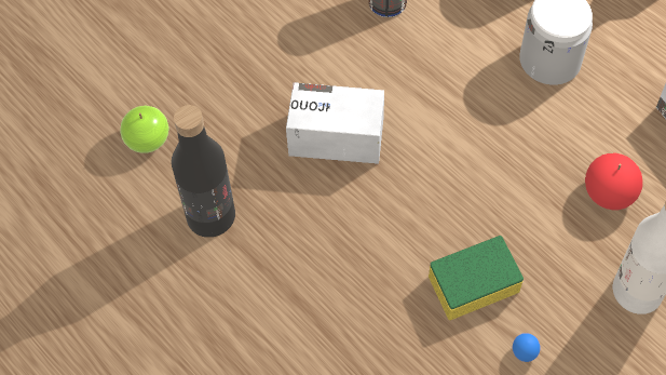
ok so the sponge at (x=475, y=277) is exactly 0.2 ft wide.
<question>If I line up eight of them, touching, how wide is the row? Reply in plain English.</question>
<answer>It works out to 1.6 ft.</answer>
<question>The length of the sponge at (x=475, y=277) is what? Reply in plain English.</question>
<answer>It's 0.3 ft long.</answer>
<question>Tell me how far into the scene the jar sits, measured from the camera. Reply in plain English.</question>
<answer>The depth is 4.2 ft.</answer>
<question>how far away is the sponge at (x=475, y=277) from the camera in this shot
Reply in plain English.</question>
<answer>That's 3.9 ft.</answer>
